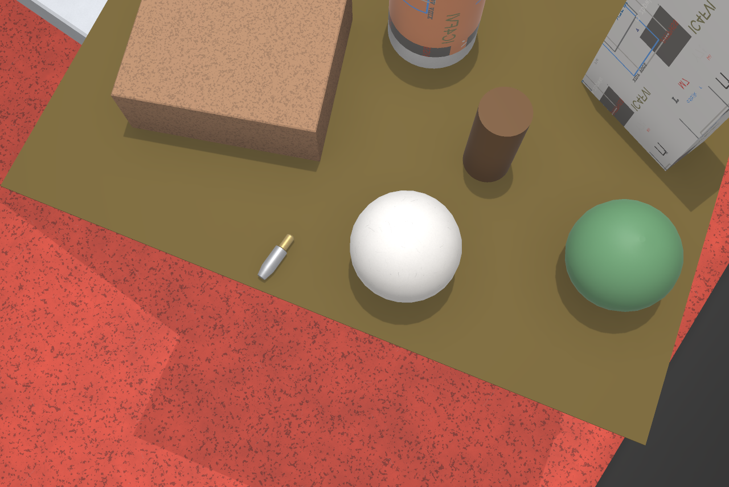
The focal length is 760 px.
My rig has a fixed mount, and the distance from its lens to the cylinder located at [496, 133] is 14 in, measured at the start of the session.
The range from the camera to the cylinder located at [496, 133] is 14 in.
